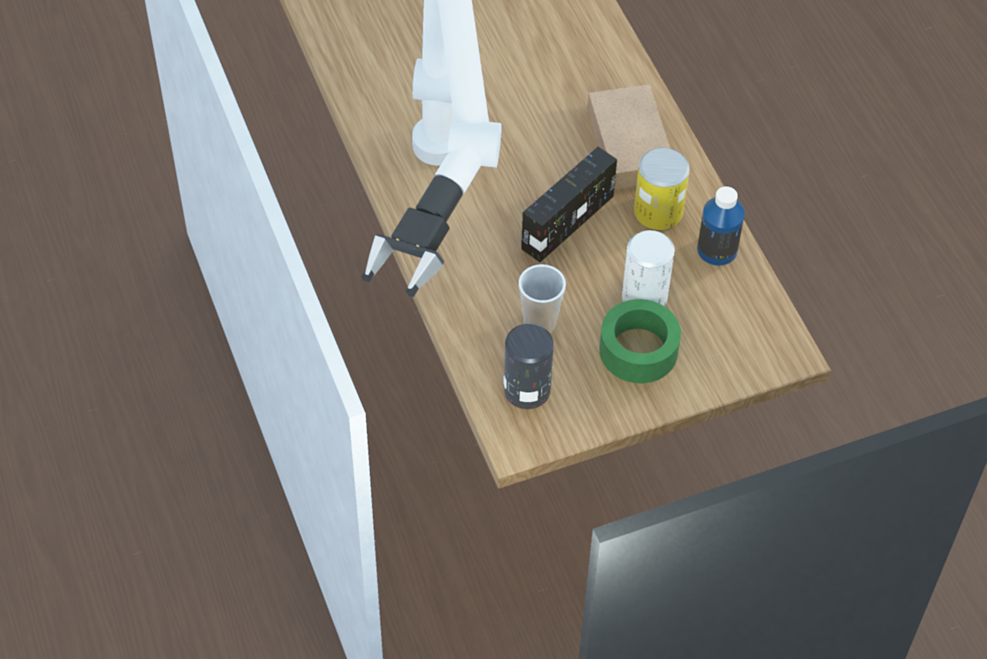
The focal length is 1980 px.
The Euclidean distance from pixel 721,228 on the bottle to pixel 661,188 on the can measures 0.11 metres.
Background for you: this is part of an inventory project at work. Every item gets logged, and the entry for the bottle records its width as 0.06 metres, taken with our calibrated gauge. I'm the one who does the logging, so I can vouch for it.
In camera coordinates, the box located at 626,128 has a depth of 3.09 metres.
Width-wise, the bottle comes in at 0.06 metres.
